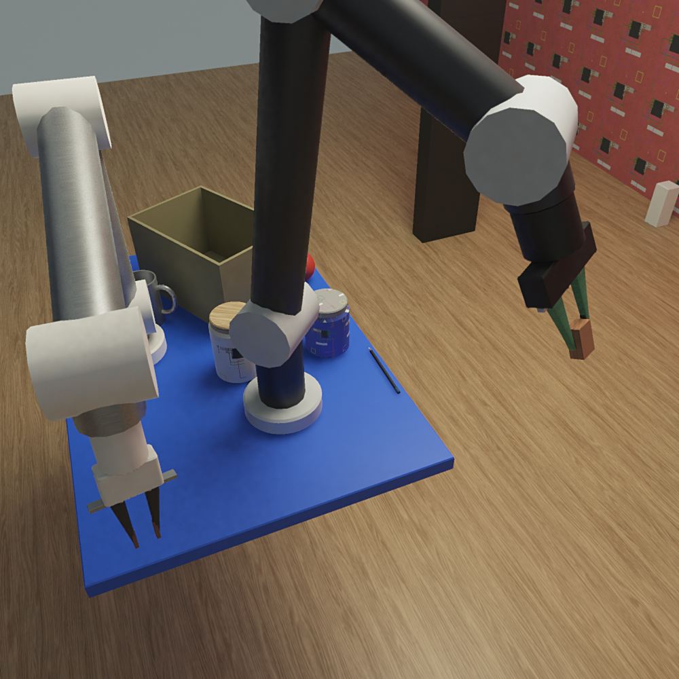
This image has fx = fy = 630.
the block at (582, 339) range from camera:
31.7 inches.
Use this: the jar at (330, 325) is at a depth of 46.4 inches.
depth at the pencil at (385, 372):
46.8 inches.
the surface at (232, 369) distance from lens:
45.3 inches.
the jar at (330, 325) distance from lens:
46.4 inches.
